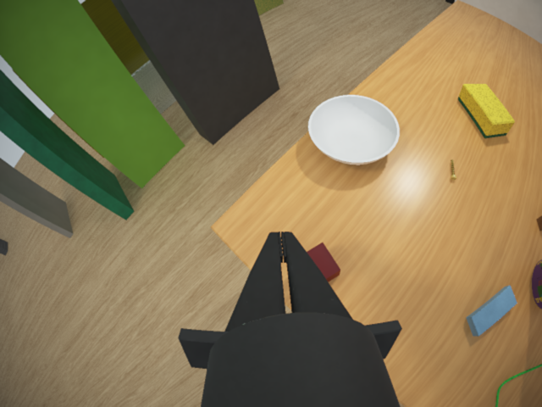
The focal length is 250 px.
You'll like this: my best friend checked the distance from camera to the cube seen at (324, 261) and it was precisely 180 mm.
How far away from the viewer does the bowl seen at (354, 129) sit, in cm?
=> around 25.4 centimetres
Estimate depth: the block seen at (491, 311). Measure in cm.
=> around 13.6 centimetres
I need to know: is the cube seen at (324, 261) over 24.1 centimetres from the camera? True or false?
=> false
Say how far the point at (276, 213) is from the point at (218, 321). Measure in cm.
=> around 63.6 centimetres
